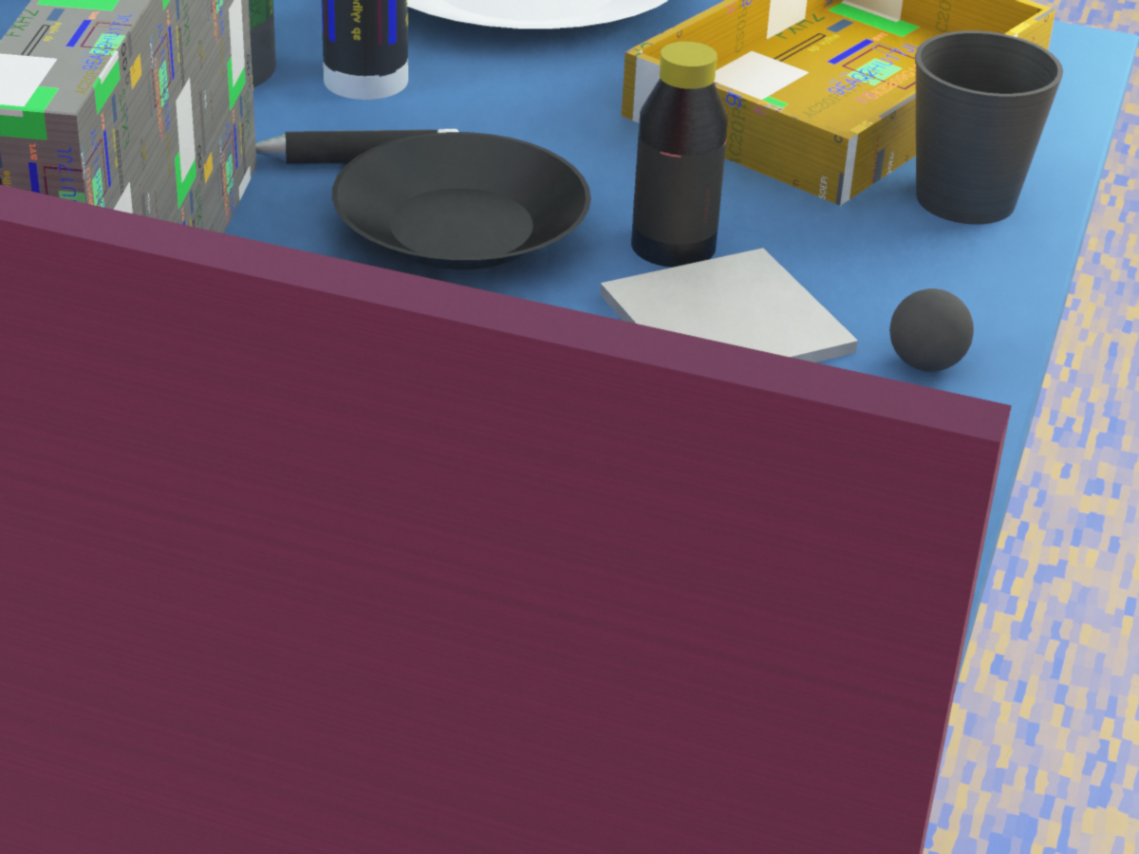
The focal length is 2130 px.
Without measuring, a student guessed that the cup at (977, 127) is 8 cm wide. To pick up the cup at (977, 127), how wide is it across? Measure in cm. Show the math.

Distance ≈ 120.4 cm
Opposite edges: (916, 128), (1043, 128)
Size in pixels = 1043 - 916 = 127 px
Real size = distance · size in pixels / focal length = 120.4 · 127 / 2130 = 7.2 cm
